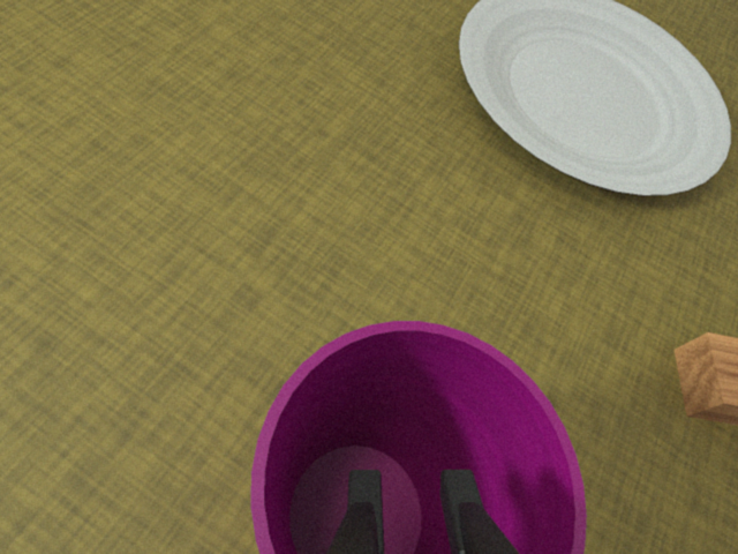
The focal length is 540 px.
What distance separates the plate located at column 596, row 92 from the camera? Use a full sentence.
In camera coordinates, the plate located at column 596, row 92 has a depth of 373 mm.

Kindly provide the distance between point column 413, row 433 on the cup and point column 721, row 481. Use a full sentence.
As the crow flies, point column 413, row 433 on the cup to point column 721, row 481 is 164 mm.

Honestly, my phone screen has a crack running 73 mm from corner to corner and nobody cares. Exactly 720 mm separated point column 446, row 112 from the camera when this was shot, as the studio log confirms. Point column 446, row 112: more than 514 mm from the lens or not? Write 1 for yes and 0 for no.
1

